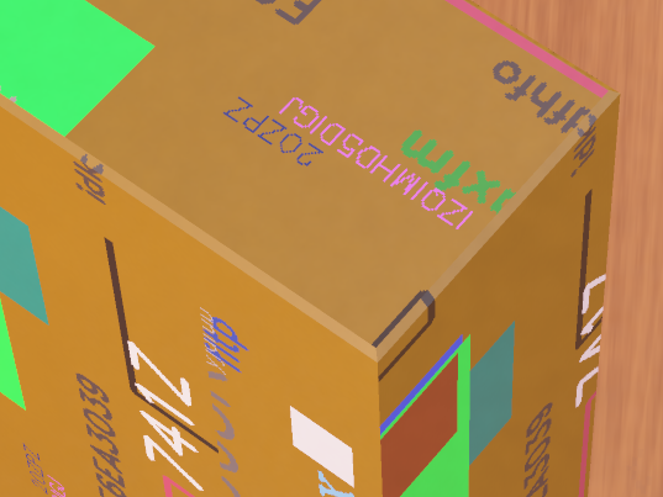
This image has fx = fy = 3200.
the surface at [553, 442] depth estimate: 359 mm.
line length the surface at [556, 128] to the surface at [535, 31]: 223 mm.
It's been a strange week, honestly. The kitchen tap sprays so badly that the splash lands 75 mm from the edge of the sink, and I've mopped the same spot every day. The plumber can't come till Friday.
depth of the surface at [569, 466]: 370 mm.
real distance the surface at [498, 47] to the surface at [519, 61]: 3 mm.
